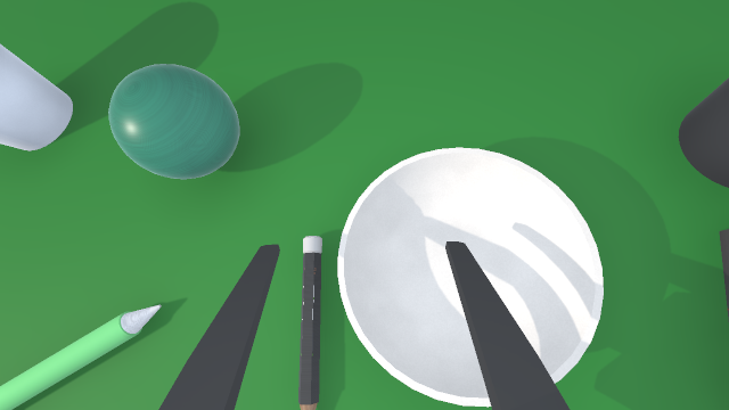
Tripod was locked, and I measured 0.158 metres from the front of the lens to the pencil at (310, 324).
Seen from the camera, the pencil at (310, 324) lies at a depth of 0.158 metres.
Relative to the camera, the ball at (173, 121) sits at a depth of 0.154 metres.
